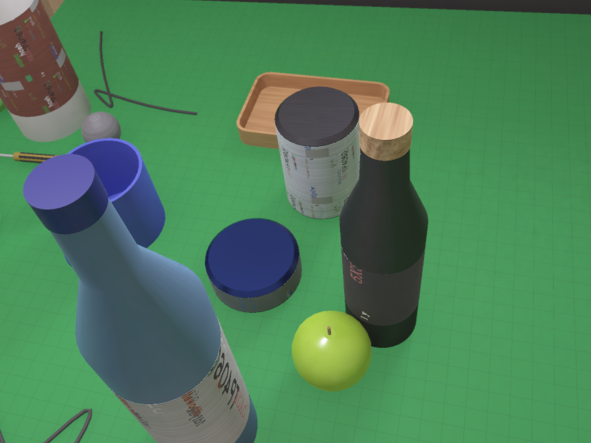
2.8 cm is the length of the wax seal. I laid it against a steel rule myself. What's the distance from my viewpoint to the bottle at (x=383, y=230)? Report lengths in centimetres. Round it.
39
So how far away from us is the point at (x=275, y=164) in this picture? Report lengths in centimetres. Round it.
65
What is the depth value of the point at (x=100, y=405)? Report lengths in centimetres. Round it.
51
